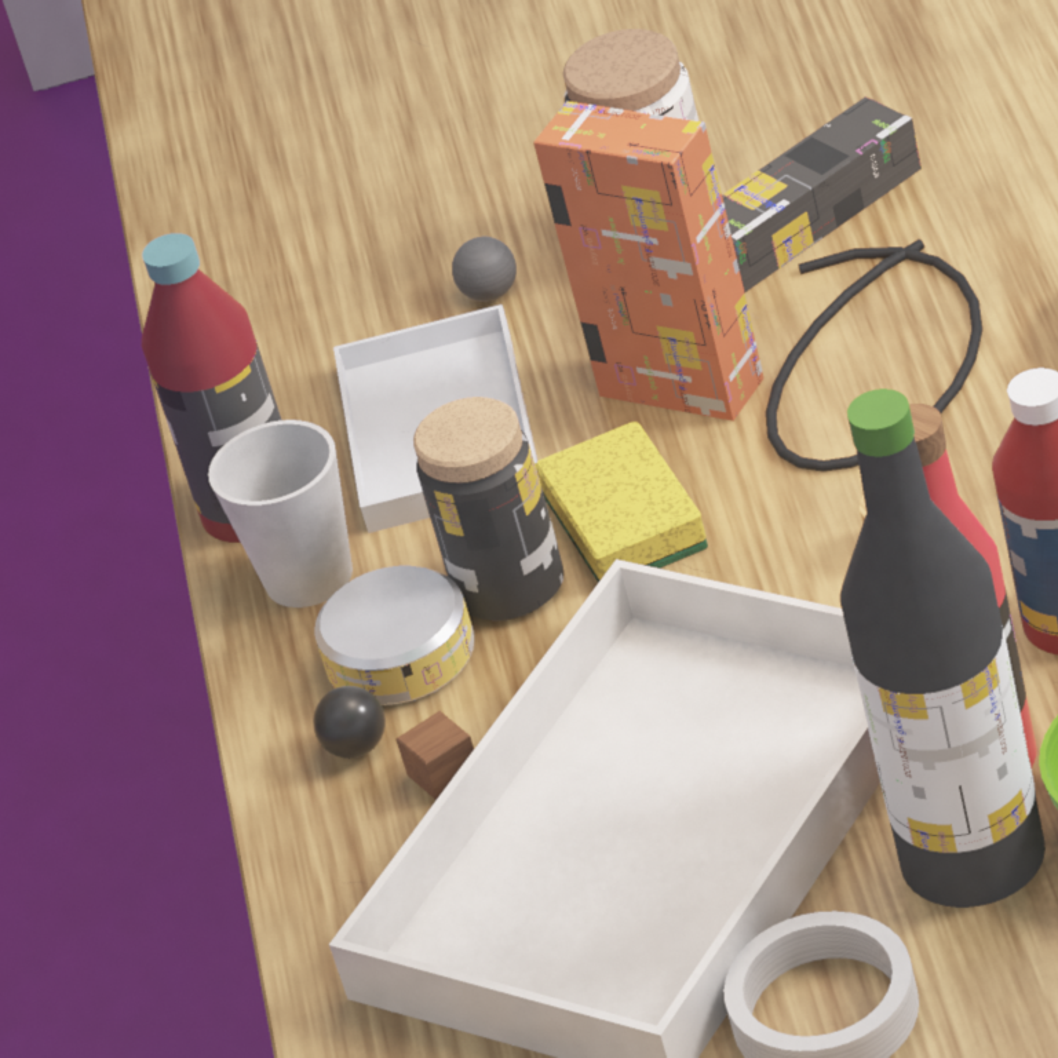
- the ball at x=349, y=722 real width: 0.04 m
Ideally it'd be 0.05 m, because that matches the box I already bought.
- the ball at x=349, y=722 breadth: 0.04 m
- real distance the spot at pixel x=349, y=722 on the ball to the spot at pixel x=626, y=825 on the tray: 0.17 m
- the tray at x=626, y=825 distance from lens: 2.45 m
